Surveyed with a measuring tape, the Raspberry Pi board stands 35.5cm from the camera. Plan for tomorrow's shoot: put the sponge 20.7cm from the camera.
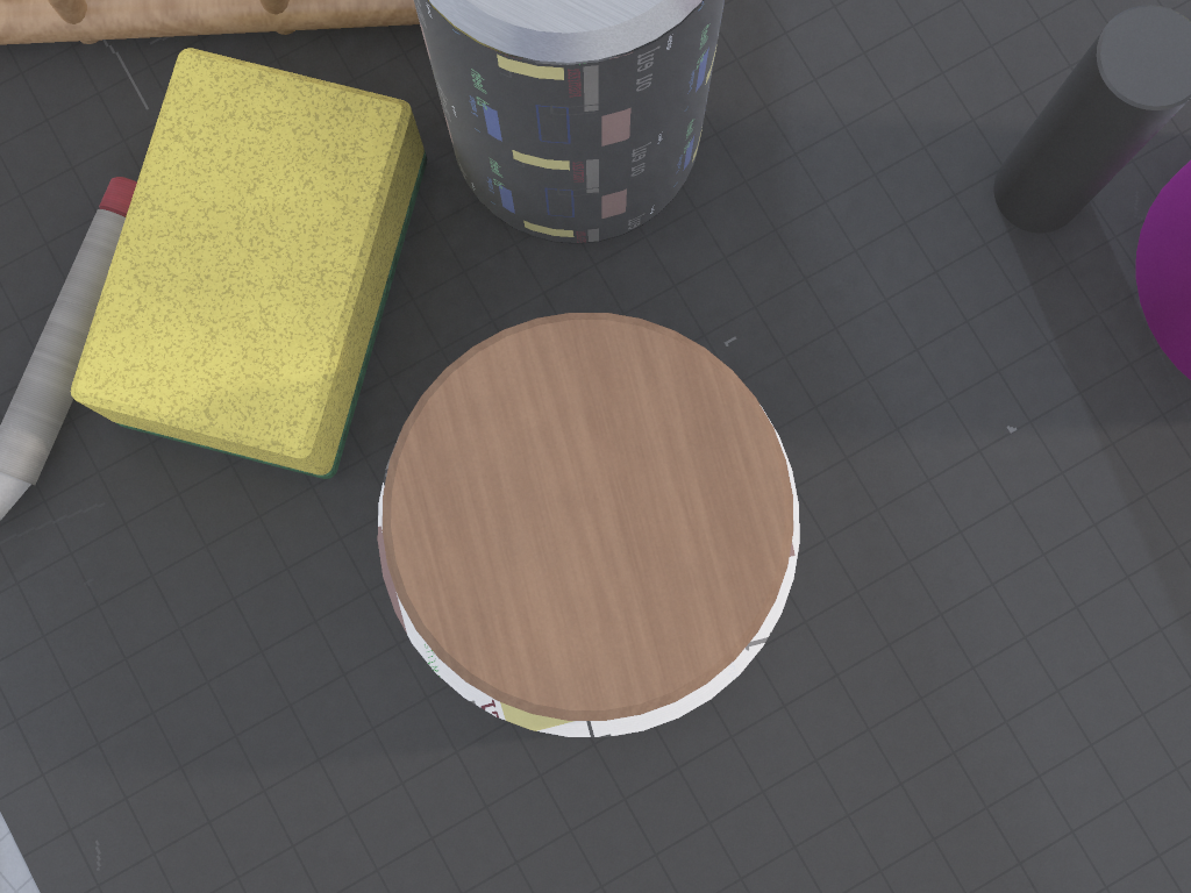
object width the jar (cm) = 8.1
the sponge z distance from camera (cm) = 36
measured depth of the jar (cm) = 29.2
